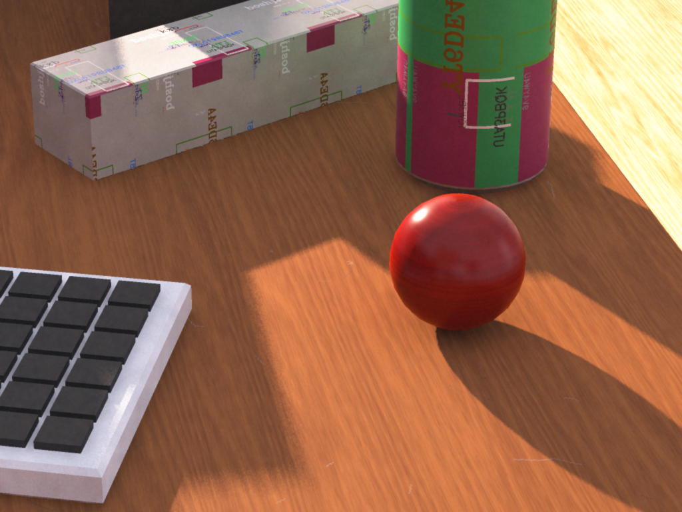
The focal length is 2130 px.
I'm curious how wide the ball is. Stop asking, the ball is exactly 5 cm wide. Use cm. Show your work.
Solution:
Physical size = 5.0 cm, as given
There's nothing to calculate: the width is 5.0 cm.
